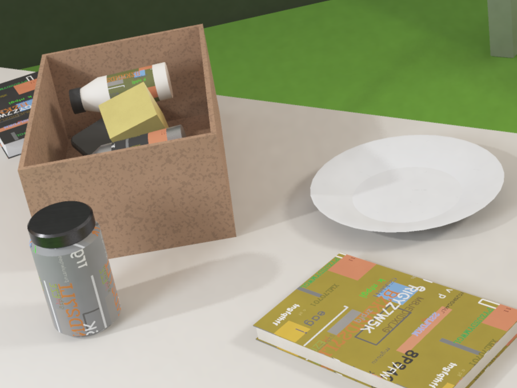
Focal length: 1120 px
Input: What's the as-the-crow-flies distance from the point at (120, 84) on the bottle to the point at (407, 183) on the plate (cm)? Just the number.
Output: 35
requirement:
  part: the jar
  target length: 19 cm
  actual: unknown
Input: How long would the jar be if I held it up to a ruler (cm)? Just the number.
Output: 12.7
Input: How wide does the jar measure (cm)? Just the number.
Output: 6.5
